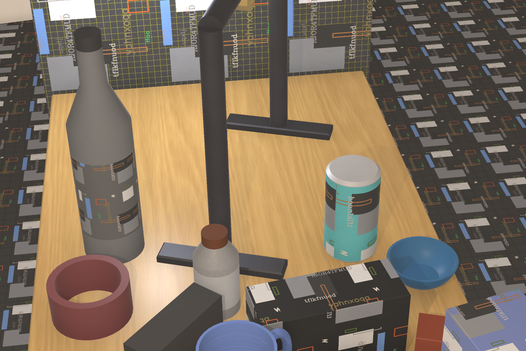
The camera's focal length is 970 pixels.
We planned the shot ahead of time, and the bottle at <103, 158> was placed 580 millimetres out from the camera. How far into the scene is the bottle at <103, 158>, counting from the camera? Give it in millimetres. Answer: 580
